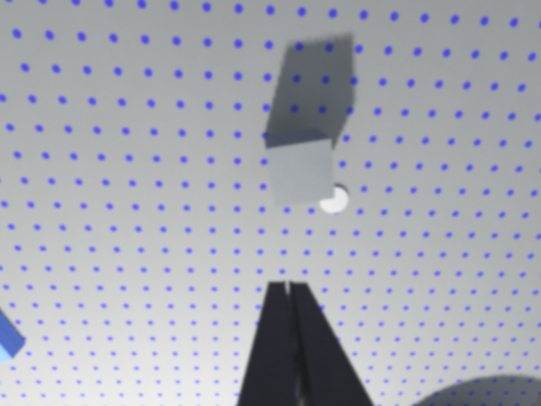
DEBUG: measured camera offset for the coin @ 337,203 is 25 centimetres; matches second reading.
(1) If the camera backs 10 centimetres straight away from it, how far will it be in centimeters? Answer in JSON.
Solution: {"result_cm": 35}
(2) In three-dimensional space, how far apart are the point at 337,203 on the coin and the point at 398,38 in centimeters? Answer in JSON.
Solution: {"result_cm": 13.9}
